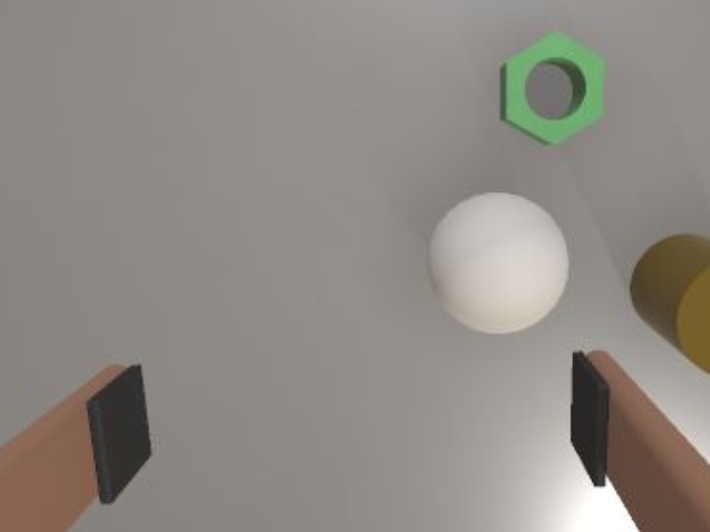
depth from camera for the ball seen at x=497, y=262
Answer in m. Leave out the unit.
0.195
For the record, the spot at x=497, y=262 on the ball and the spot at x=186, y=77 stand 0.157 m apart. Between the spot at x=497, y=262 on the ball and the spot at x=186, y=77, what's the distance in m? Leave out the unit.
0.157
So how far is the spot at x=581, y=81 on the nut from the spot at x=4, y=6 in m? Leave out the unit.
0.244
